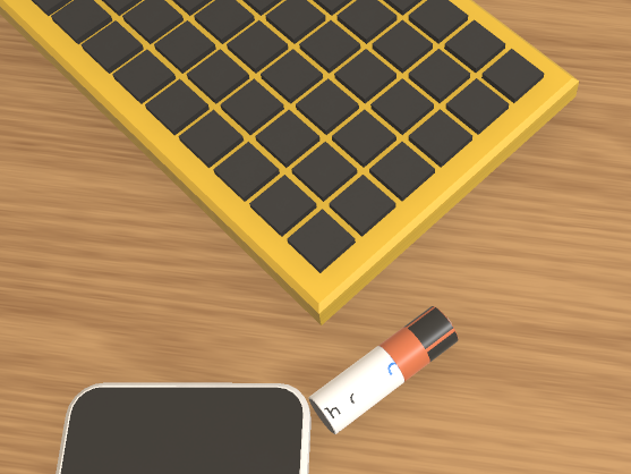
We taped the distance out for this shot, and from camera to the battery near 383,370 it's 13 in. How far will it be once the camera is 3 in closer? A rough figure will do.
10 in
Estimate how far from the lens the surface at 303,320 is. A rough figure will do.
about 14 in
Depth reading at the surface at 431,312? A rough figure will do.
about 13 in
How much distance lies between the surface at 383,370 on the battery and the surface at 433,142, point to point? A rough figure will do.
about 3 in
